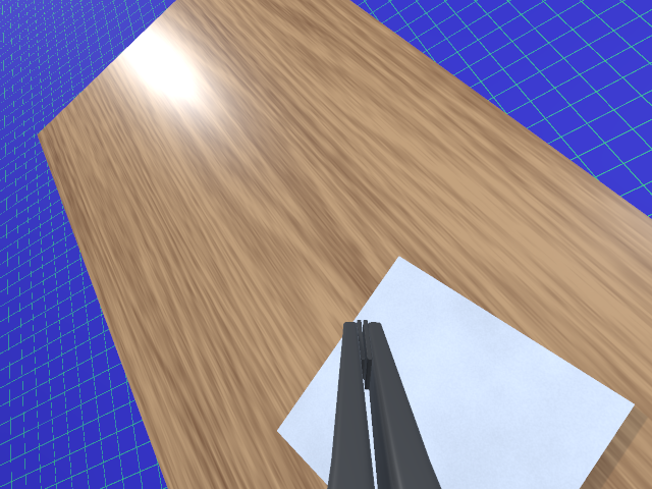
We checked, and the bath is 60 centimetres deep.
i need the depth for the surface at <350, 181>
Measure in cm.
18.4 centimetres
